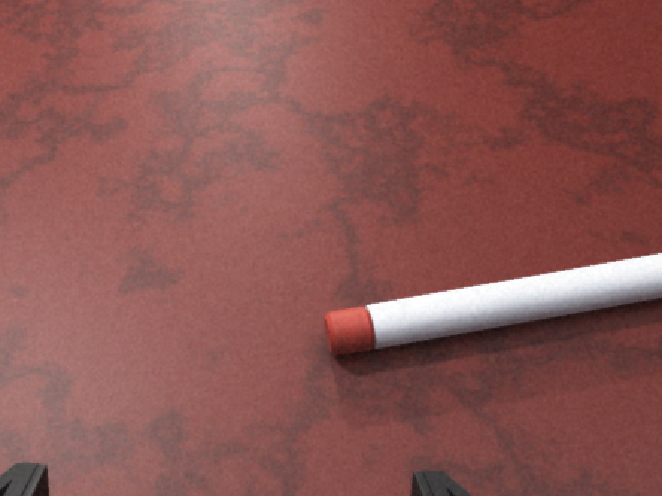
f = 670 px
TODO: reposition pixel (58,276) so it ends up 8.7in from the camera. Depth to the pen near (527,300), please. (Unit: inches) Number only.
6.1
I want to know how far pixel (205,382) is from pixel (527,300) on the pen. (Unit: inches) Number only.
3
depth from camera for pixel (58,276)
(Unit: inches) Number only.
6.8
